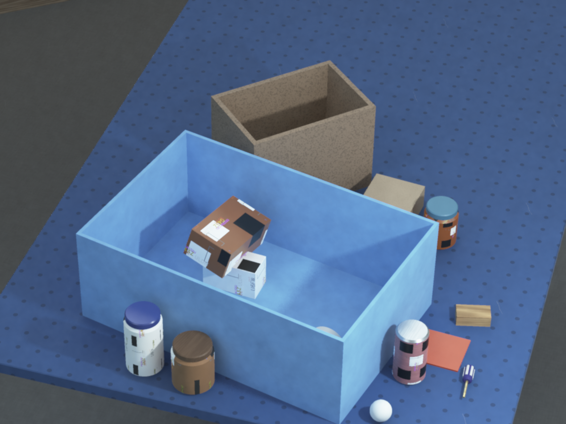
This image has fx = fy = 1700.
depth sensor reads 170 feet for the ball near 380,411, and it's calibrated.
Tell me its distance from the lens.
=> It looks closer to 10.7 feet, so I'd double-check that 170 feet.
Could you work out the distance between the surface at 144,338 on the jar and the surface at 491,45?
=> 4.7 feet.
